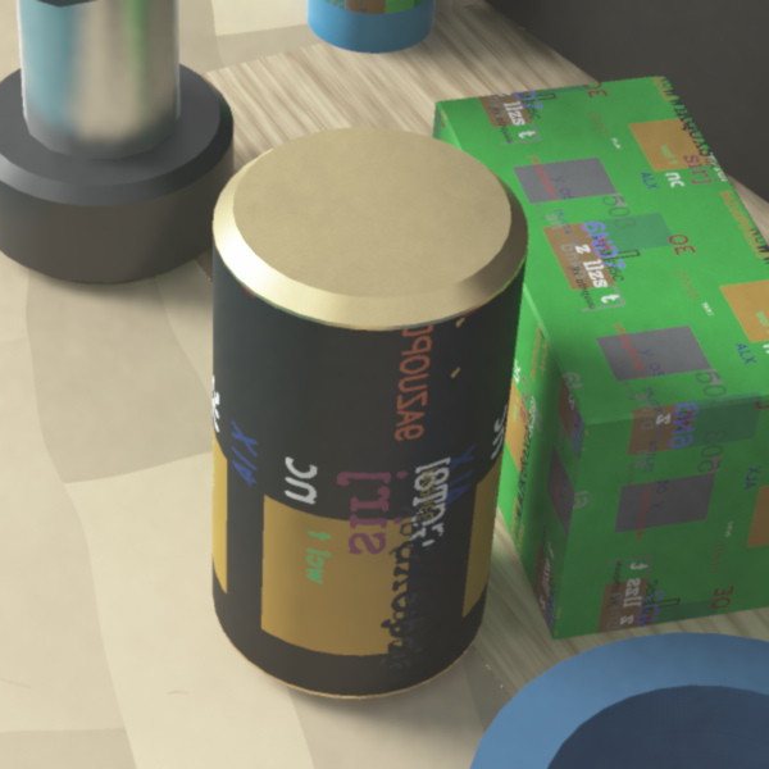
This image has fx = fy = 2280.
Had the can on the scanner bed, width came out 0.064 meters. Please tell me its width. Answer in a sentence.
I'll go with the given 0.064 meters.
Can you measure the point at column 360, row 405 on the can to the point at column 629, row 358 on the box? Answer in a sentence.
It comes to 0.08 meters.
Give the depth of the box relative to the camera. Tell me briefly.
0.515 meters from the camera.
